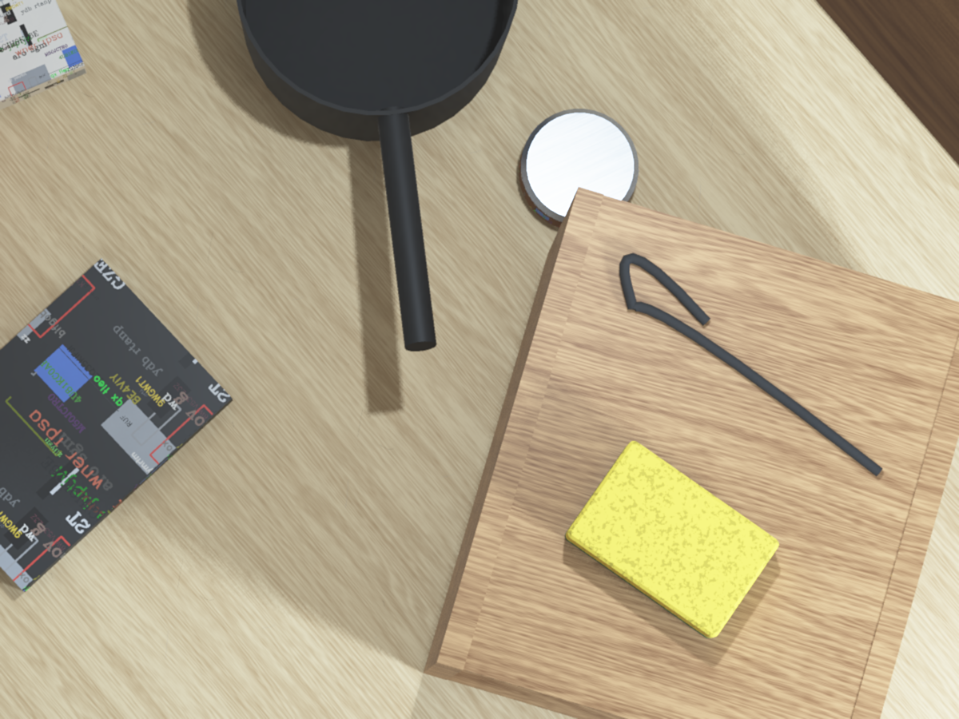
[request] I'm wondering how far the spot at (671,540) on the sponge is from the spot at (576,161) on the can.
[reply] 0.41 metres
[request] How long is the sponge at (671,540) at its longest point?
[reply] 0.11 metres
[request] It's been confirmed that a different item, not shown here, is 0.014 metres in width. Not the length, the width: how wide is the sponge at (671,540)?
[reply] 0.08 metres
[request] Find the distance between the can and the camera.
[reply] 2.39 metres
